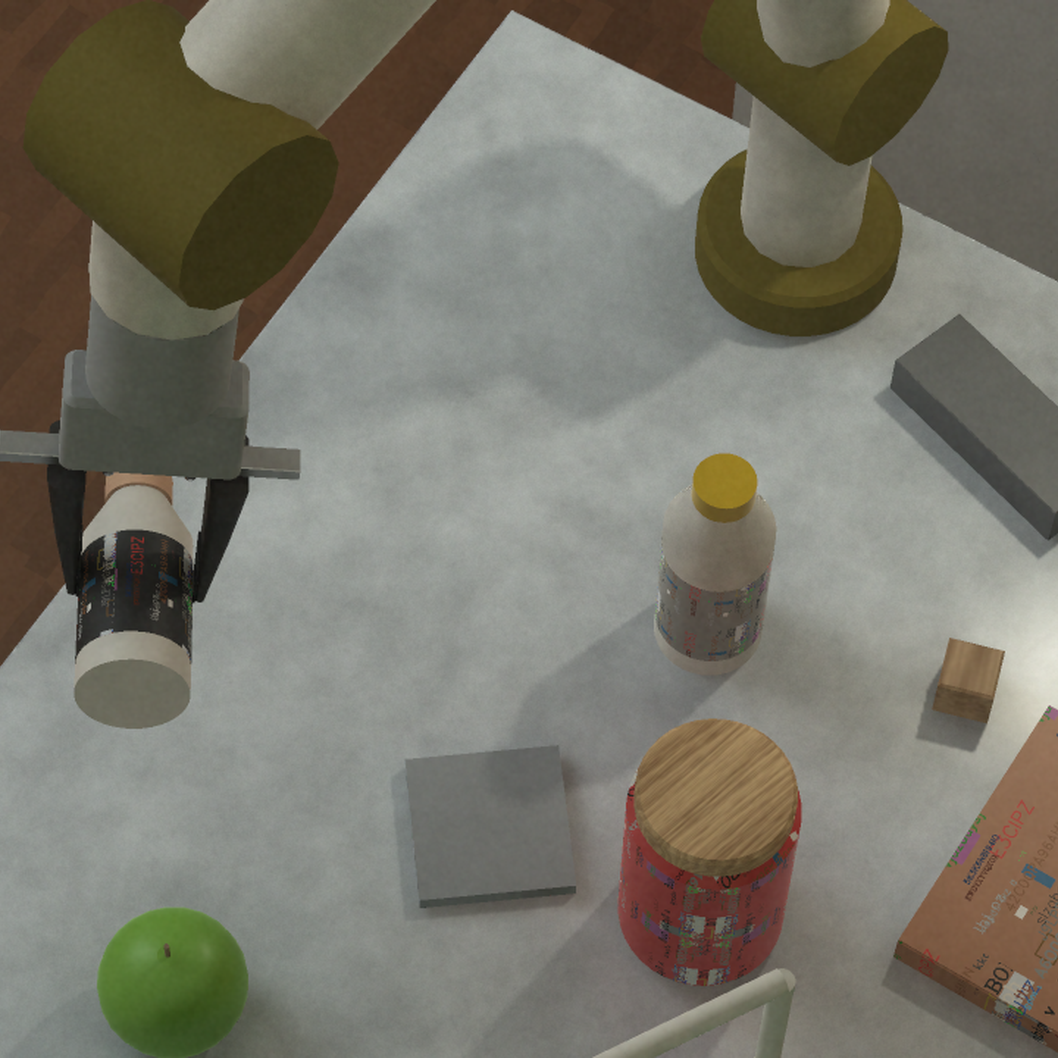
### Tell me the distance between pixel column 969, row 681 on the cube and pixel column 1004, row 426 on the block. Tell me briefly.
Roughly 0.15 m.

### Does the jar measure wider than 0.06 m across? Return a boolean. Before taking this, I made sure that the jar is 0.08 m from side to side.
True

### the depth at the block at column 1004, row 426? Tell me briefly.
1.91 m from the camera.

